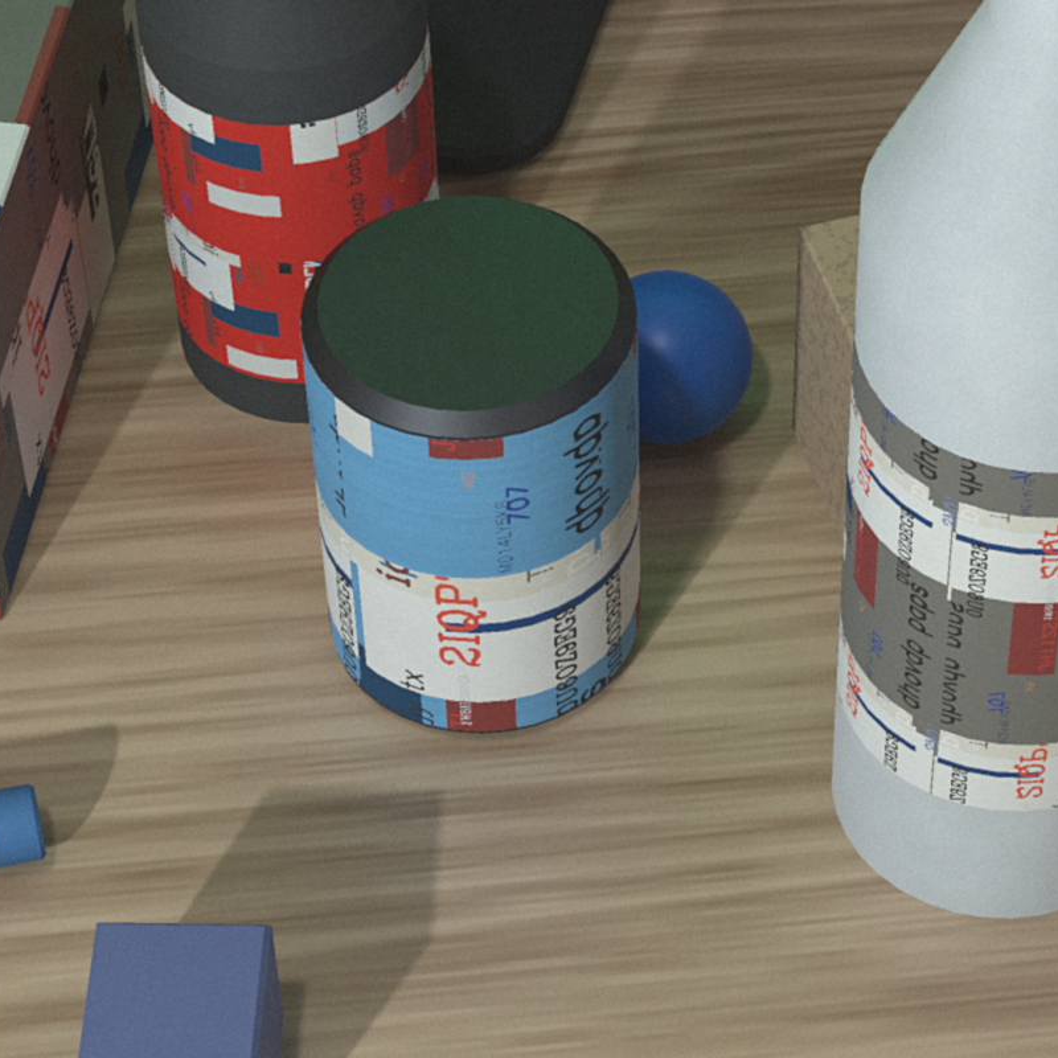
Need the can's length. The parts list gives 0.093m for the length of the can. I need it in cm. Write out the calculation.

True size ≈ 9.3 cm (your figure)
There's nothing to calculate: the length is 9.3 cm.
